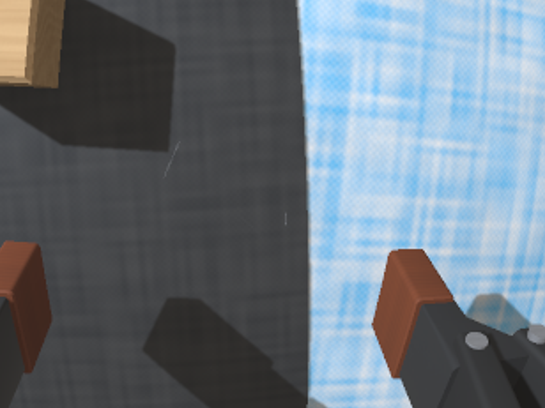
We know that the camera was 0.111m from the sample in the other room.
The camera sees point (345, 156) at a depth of 0.157m.
